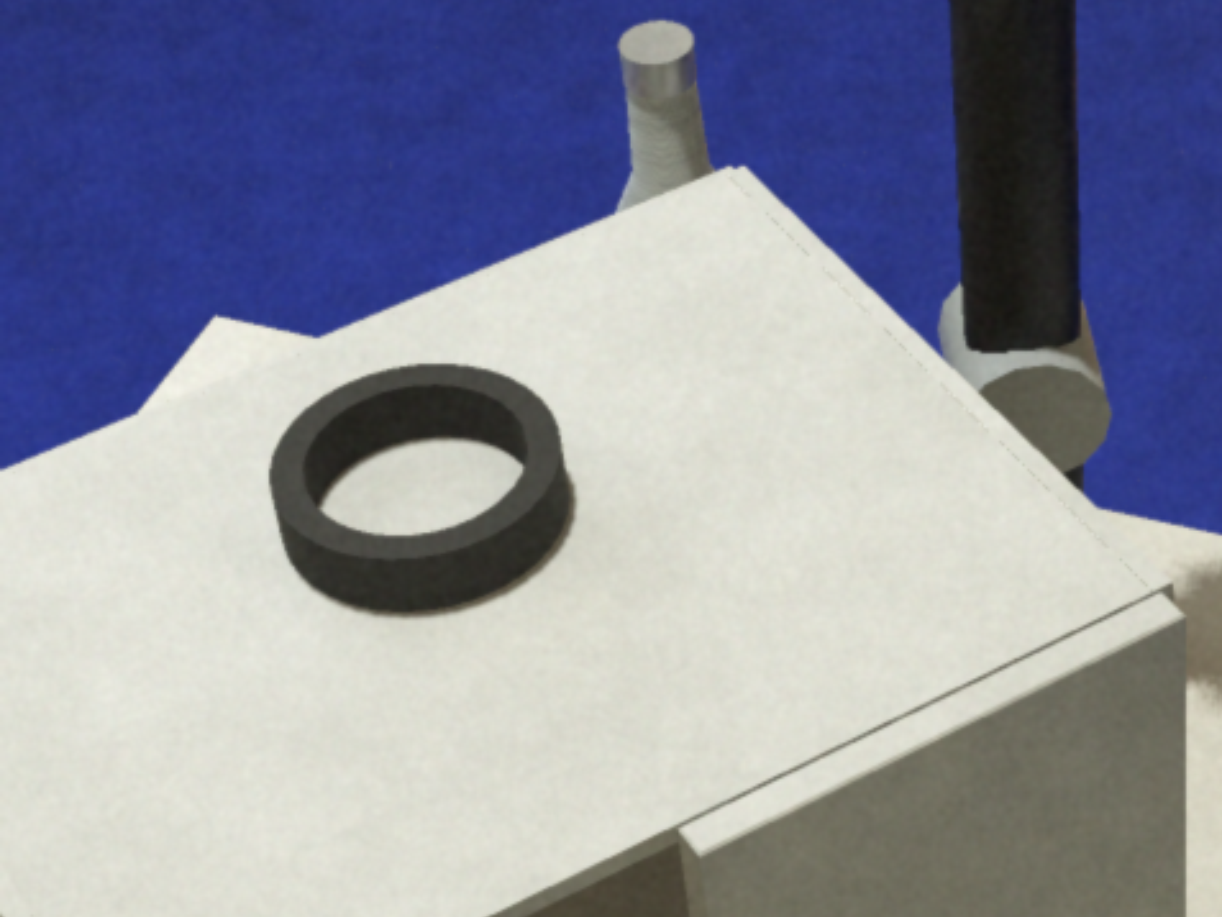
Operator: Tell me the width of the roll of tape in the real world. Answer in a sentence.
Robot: Measured across, the roll of tape comes to 0.096 meters.
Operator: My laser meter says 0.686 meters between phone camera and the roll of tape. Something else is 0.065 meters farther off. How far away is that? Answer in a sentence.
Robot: It works out to 0.751 meters.
